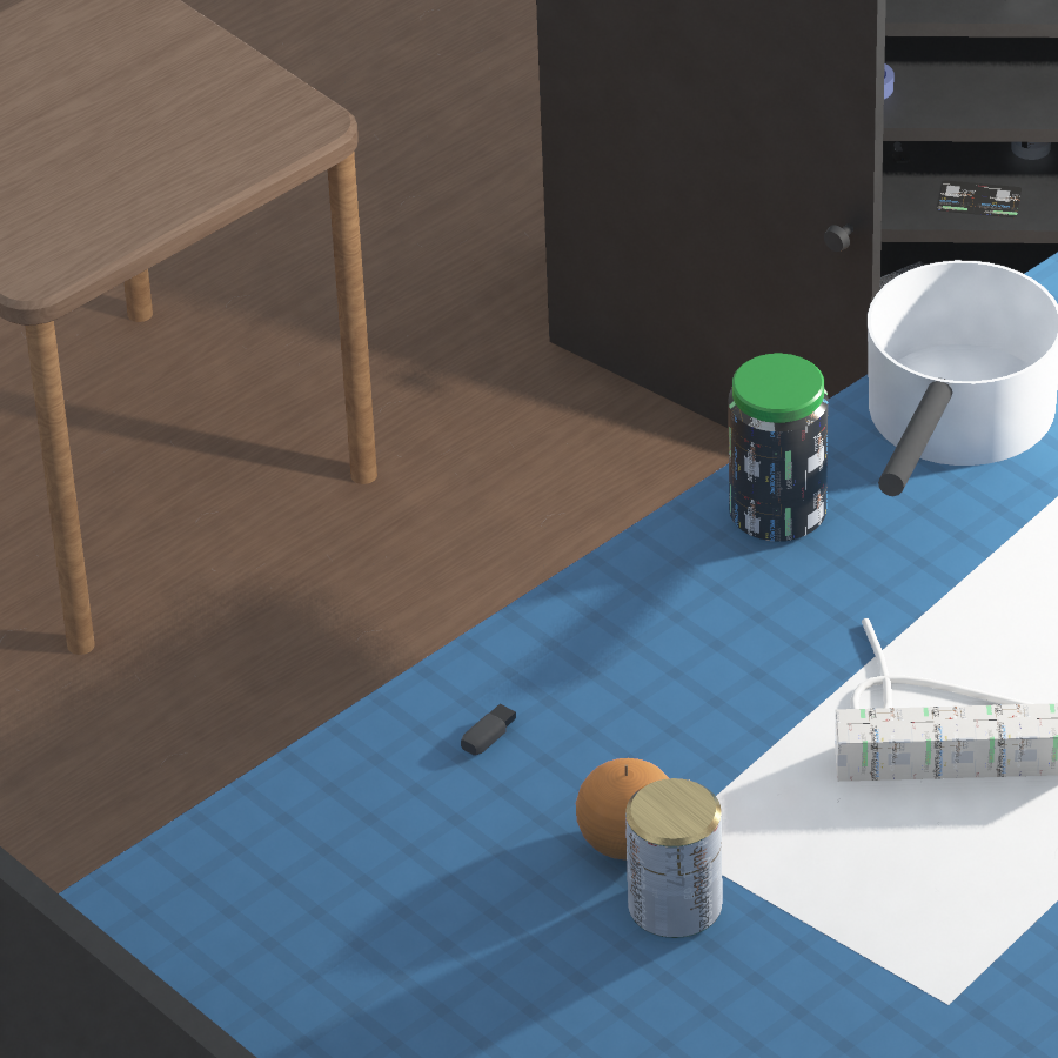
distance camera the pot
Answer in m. Depth: 4.27 m.
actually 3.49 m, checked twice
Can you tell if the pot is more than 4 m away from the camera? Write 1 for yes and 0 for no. 0
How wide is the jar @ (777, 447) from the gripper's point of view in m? 0.07 m wide.
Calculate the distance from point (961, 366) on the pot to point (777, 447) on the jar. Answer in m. It comes to 0.25 m.
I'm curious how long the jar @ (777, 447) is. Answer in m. 0.13 m end to end.
